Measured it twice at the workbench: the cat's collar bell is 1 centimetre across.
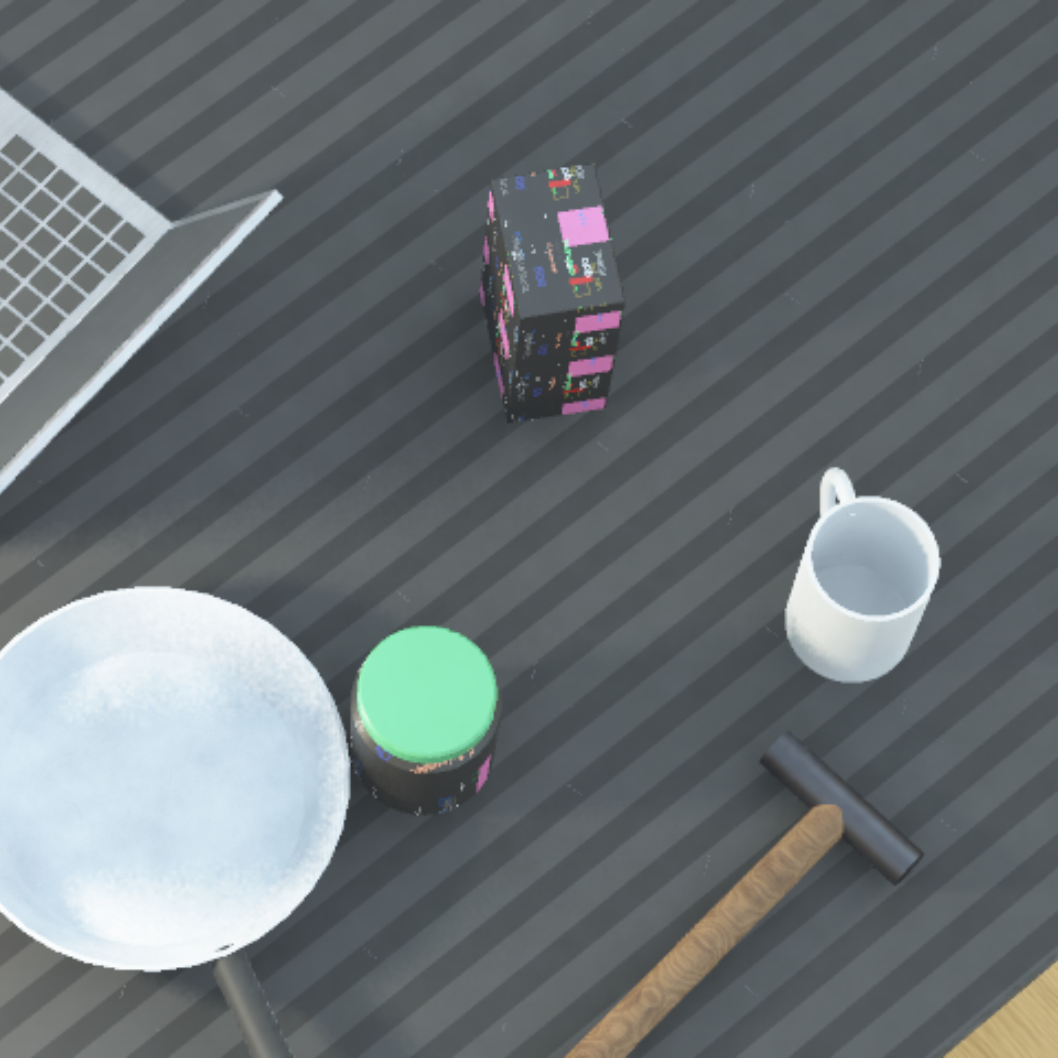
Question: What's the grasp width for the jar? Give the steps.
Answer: Depth: about 230.6 cm
Opposite edges: (351, 720), (499, 720)
Size in the image = 499 - 351 = 148 px
Focal length: about 3940 px
Actual size = depth * size in the image / focal length = 230.6 * 148 / 3940 = 8.7 cm
